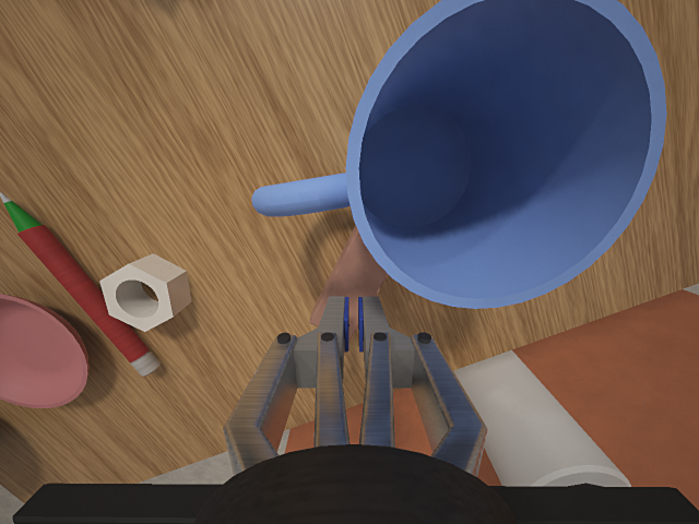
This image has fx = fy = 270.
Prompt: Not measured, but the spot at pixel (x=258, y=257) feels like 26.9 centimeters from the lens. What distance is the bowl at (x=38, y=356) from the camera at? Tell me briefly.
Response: Maybe 19.3 centimeters.

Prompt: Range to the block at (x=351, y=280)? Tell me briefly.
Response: 15.4 centimeters or so.

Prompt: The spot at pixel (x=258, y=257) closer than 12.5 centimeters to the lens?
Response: no

